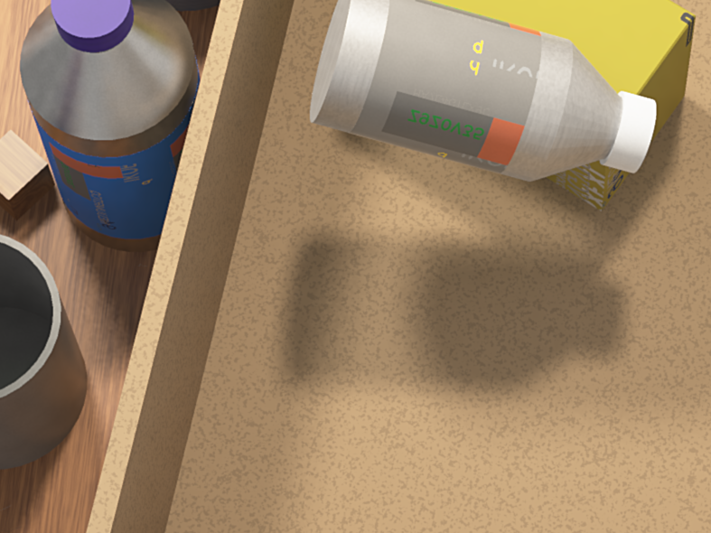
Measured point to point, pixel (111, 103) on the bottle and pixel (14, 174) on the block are 122 mm apart.
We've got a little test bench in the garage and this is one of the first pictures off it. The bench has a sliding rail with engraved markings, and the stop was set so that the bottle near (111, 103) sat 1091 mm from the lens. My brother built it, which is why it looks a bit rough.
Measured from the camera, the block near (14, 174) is 1193 mm away.
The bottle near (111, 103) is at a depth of 1091 mm.
